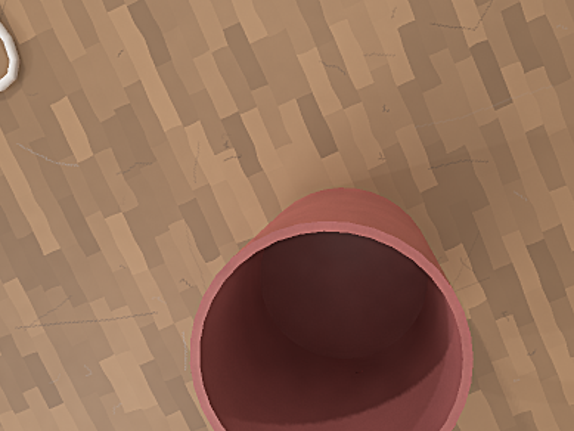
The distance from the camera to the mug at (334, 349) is 29.5 centimetres.
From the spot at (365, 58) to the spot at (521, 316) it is 14.1 centimetres.
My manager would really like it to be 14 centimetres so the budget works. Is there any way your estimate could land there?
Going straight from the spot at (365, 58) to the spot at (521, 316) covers 14.1 centimetres.
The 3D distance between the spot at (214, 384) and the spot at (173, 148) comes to 13.3 centimetres.
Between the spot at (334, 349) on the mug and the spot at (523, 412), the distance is 9.7 centimetres.
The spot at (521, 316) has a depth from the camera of 28.6 centimetres.
